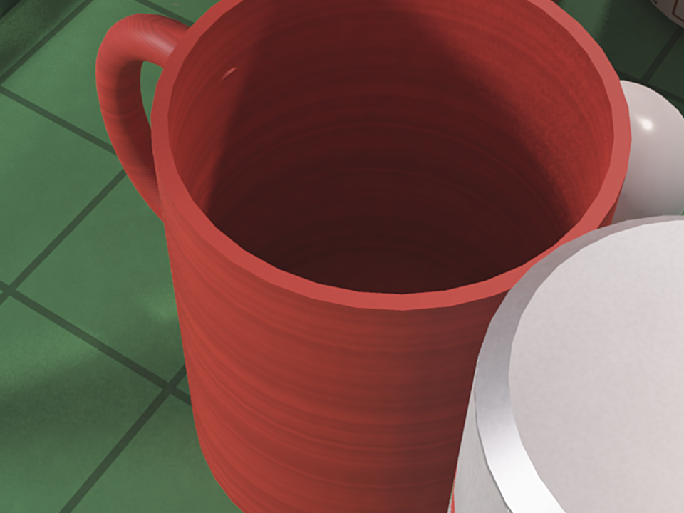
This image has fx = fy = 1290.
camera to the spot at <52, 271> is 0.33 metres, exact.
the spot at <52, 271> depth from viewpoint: 0.33 metres
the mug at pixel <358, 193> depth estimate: 0.31 metres
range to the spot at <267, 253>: 0.314 metres
